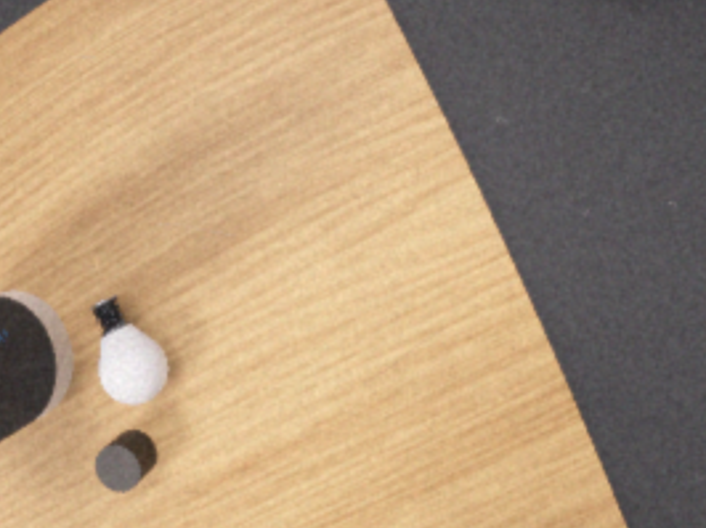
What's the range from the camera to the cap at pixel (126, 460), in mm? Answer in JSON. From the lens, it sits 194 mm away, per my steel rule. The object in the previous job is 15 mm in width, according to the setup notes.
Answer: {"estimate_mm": 194}
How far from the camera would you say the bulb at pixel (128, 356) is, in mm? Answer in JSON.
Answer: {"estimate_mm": 190}
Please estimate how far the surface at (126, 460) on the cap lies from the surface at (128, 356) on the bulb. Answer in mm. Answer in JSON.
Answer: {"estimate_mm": 30}
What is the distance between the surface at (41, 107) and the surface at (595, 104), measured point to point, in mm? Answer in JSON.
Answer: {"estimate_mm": 162}
